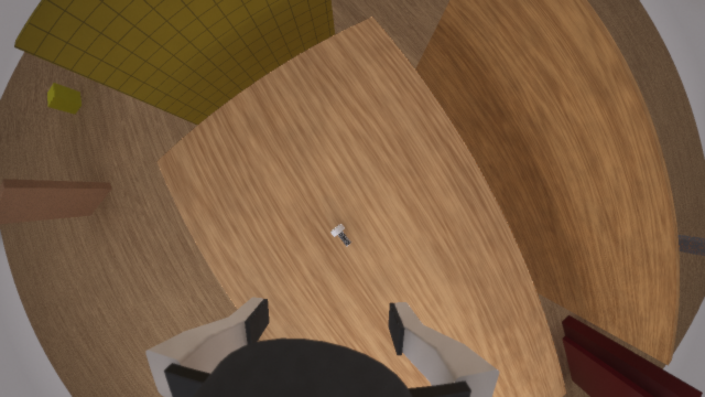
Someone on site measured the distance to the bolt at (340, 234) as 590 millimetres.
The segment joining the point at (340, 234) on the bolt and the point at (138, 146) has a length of 2362 millimetres.
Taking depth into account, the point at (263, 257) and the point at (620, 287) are 1182 millimetres apart.
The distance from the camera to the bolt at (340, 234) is 590 millimetres.
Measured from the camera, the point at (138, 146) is 1875 millimetres away.
